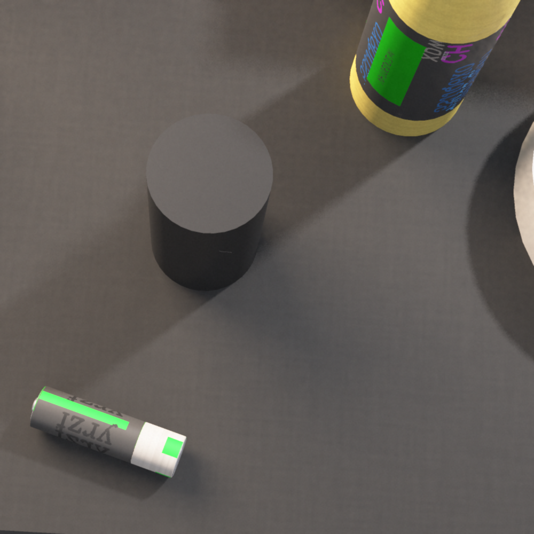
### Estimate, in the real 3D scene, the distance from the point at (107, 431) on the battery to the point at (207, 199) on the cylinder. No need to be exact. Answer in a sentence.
It comes to 3 in.

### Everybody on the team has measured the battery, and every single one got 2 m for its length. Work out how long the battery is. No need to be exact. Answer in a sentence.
Roughly 2 in. The 2 m figure must have the wrong number or unit.

